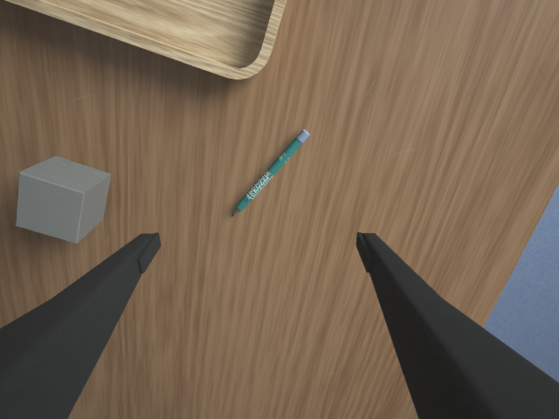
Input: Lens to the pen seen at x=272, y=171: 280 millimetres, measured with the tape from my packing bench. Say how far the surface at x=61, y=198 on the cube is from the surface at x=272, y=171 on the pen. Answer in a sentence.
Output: It comes to 157 millimetres.
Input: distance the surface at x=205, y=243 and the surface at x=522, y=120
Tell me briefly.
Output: Straight line: 286 millimetres.
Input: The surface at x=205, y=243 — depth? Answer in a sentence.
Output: The depth is 315 millimetres.
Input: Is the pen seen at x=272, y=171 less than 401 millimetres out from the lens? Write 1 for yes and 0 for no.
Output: 1
